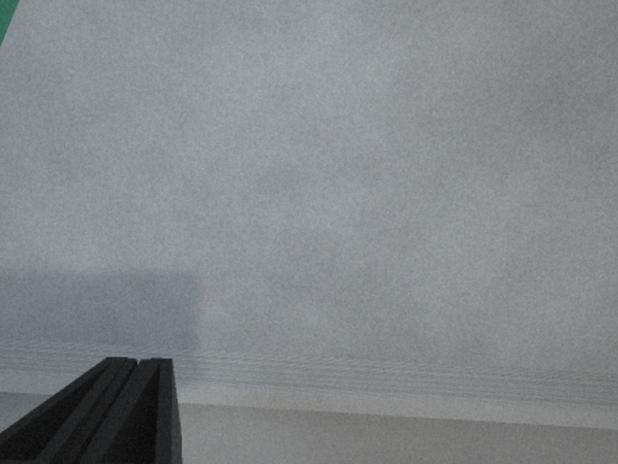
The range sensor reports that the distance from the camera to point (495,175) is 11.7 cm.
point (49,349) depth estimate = 13.5 cm.
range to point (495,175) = 11.7 cm.
